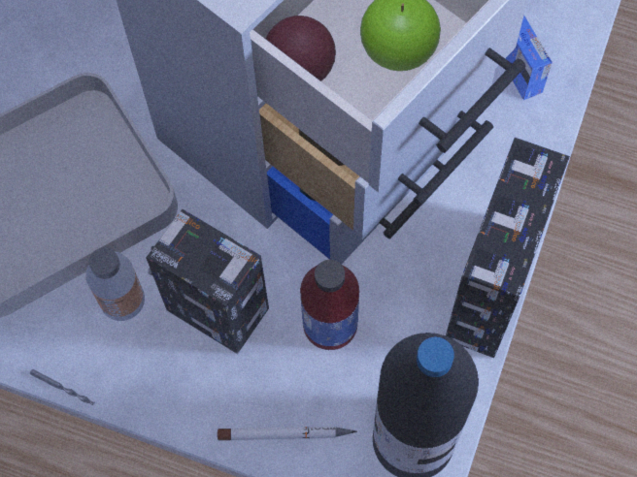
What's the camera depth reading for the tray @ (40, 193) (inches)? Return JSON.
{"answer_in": 55.2}

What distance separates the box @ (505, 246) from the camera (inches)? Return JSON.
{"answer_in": 45.5}

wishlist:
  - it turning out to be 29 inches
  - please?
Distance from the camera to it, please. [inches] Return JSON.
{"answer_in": 45.5}

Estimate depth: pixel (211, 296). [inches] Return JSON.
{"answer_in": 46.5}

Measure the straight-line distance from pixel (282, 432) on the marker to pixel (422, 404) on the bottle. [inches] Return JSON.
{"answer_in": 11.1}

